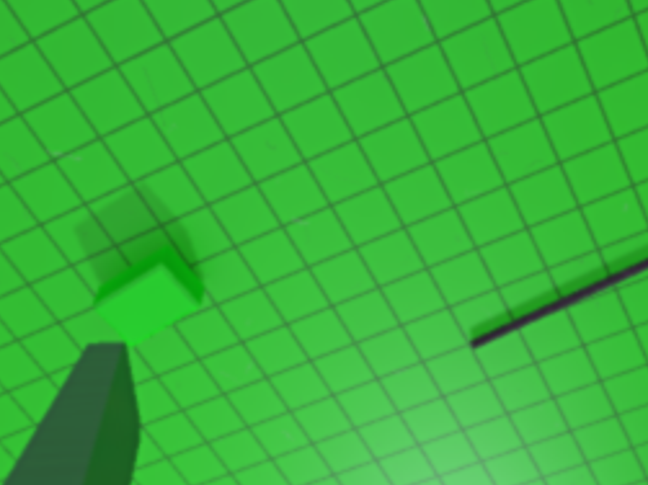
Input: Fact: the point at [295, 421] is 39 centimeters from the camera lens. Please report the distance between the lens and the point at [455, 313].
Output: Approx. 36.2 centimeters.
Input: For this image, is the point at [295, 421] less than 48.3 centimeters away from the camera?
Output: Yep.
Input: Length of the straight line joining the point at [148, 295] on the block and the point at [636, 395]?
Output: Approx. 17.3 centimeters.
